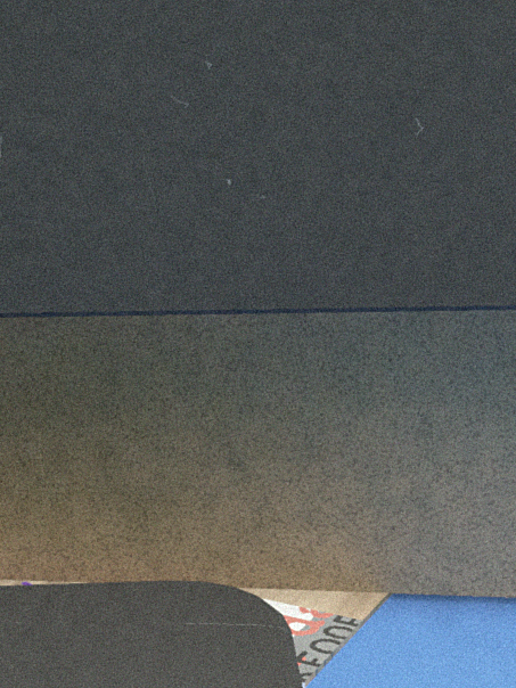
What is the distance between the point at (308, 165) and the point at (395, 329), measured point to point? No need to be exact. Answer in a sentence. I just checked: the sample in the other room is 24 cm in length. That's roughly 11 cm.
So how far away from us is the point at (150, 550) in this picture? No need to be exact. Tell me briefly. About 34 cm.
